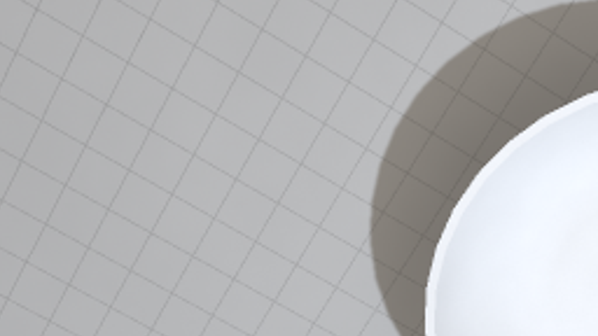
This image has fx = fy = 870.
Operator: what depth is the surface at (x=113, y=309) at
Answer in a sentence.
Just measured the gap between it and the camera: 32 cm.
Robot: Measured from the camera, the surface at (x=113, y=309) is 32 cm away.
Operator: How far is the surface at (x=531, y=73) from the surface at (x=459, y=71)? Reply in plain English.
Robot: Straight-line distance, the surface at (x=531, y=73) to the surface at (x=459, y=71): 2.4 cm.
